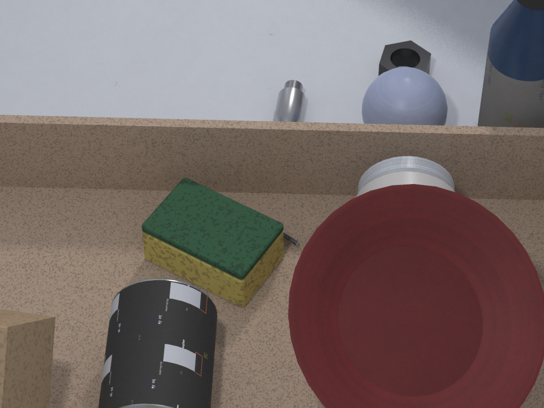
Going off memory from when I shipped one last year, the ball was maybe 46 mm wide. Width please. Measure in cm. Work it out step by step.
Distance from the camera ≈ 125.3 cm
Opposite edges: (364, 94), (445, 96)
Size in pixels = √((445 - 364)² + (96 - 94)²) = 81 px
Focal length ≈ 1630 px
Physical size = distance from the camera · size in pixels / focal length = 125.3 · 81 / 1630 = 6.2 cm
